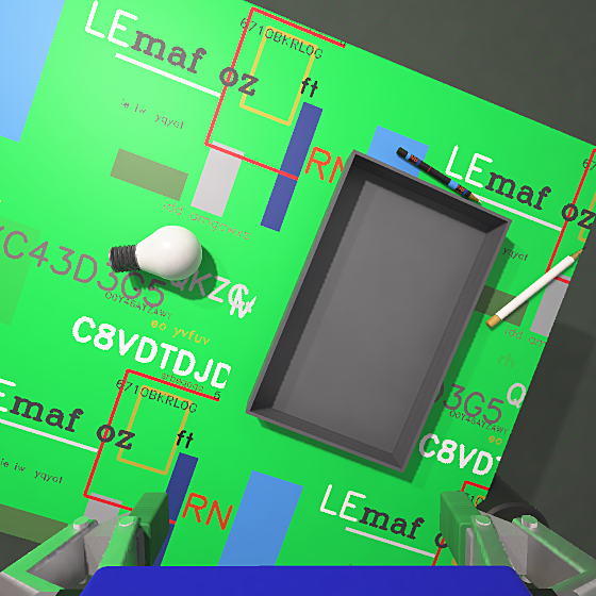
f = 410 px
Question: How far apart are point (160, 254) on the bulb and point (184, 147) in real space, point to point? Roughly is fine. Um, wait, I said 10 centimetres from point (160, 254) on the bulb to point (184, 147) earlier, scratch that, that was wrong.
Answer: 12 centimetres or so.

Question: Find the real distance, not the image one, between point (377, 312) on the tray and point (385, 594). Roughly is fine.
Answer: Approximately 35 centimetres.

